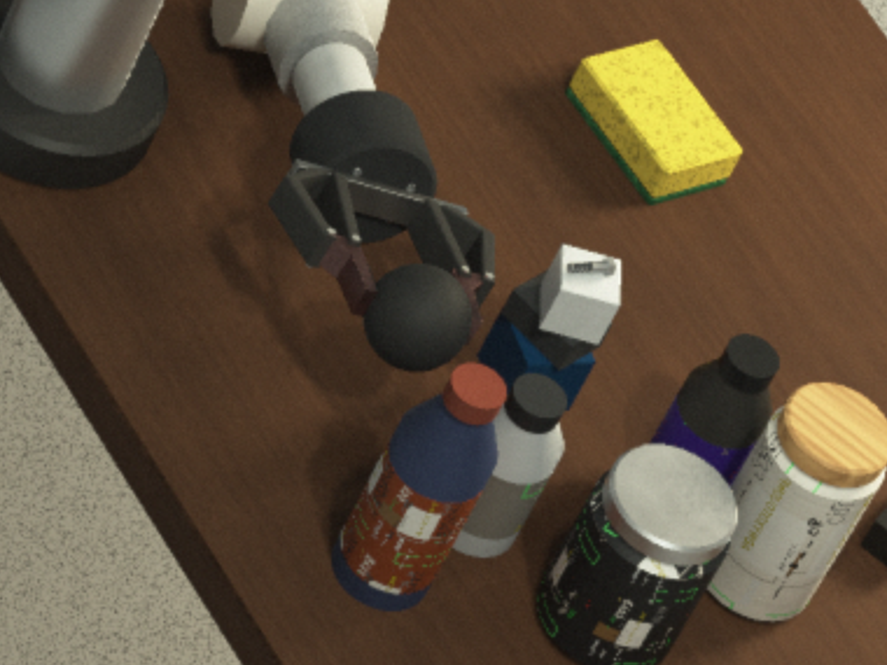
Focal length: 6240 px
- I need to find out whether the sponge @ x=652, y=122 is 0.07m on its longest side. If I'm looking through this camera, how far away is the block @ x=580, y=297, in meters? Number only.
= 3.26
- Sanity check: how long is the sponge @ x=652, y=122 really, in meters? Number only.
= 0.1
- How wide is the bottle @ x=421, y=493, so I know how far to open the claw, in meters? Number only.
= 0.05
